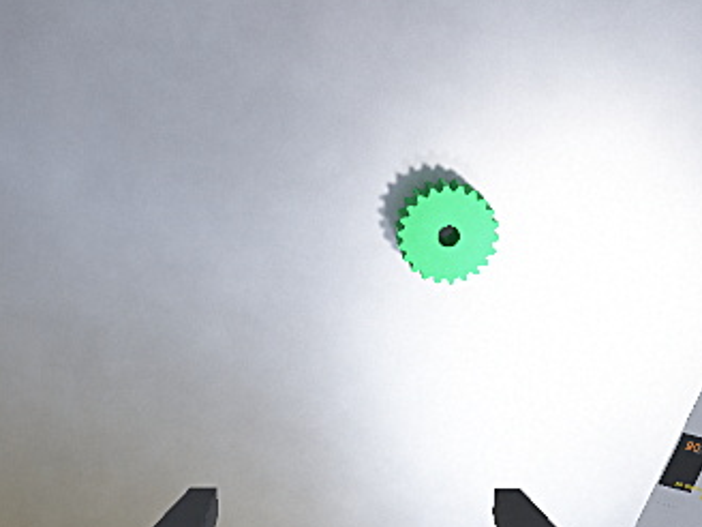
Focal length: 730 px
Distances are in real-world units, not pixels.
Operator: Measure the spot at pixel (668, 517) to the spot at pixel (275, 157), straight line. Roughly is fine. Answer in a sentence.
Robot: That's roughly 141 cm.
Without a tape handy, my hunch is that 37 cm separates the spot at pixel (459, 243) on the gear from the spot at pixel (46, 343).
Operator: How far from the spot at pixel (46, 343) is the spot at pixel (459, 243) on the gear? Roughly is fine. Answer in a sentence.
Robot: It comes to 22 cm.
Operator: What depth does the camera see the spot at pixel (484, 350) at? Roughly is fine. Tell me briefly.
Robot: Close to 38 cm.
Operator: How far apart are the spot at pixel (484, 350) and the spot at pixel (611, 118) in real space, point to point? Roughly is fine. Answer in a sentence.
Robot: It's about 13 cm.
